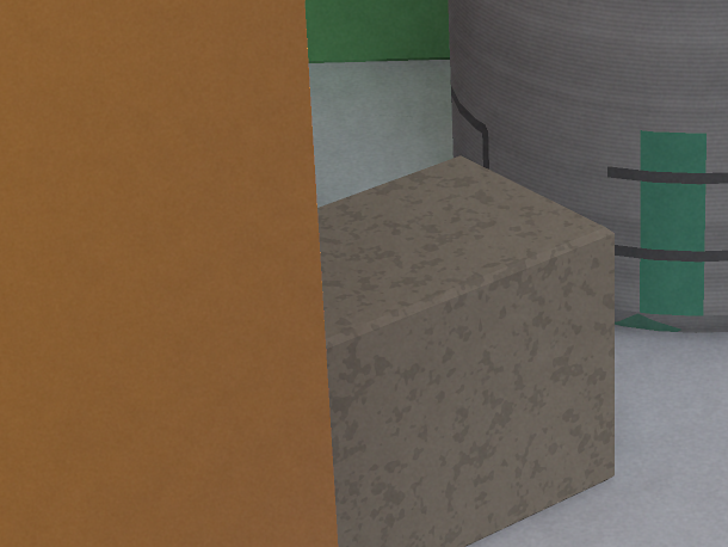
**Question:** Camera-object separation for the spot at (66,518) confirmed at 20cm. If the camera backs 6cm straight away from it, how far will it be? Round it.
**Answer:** 26cm

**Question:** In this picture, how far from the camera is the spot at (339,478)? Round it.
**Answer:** 32cm

